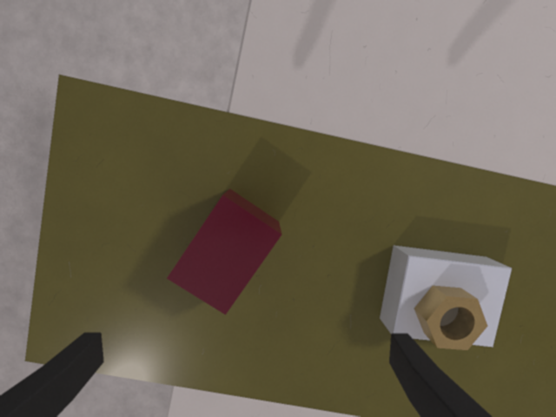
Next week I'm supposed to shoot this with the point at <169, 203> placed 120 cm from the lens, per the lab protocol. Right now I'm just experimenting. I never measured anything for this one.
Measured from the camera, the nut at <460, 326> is 24.8 cm away.
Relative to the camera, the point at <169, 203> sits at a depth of 26.6 cm.
